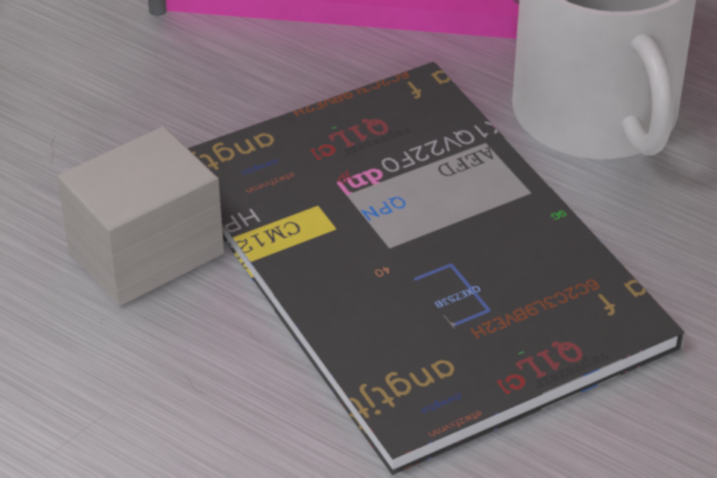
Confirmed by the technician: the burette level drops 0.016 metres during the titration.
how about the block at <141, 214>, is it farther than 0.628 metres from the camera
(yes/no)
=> yes
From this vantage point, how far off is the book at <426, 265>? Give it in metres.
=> approx. 0.86 metres
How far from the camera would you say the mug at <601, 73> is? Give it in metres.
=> approx. 0.892 metres
